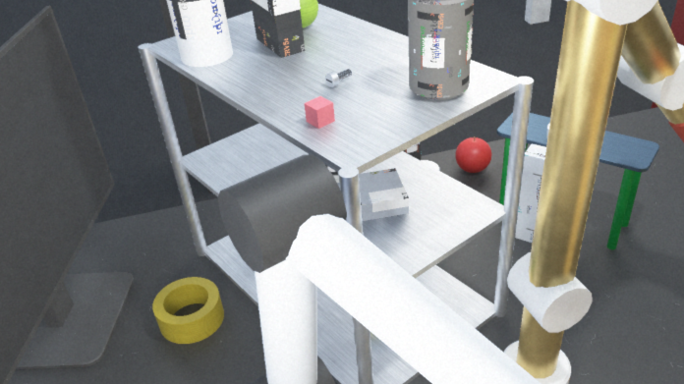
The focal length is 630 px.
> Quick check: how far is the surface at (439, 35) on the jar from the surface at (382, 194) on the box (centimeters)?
28 cm.
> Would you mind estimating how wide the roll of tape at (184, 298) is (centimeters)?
10.7 cm.
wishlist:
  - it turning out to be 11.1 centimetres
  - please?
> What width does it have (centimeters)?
10.7 cm.
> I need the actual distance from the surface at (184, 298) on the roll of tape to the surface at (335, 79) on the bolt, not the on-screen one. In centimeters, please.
52.2 cm.
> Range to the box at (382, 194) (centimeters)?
93.6 cm.
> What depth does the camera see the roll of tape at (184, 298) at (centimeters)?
112.1 cm.
